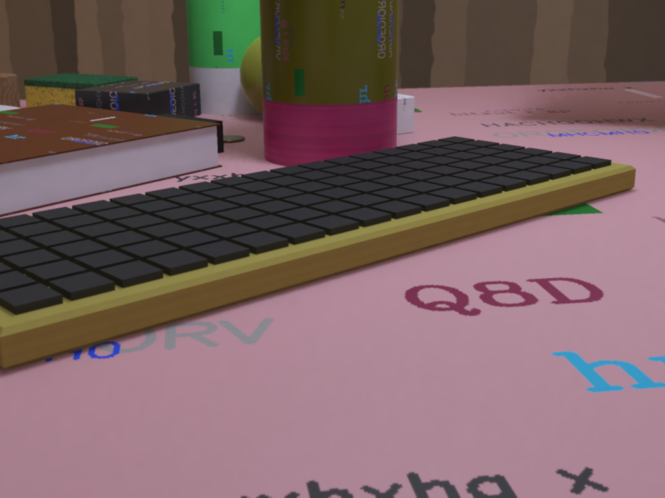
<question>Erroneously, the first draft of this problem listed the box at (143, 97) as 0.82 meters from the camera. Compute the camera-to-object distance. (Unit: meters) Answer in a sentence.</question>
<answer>In camera coordinates, the box at (143, 97) has a depth of 0.729 m.</answer>
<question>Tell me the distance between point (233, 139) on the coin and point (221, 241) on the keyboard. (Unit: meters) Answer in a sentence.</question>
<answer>The Euclidean distance from point (233, 139) on the coin to point (221, 241) on the keyboard measures 0.315 m.</answer>
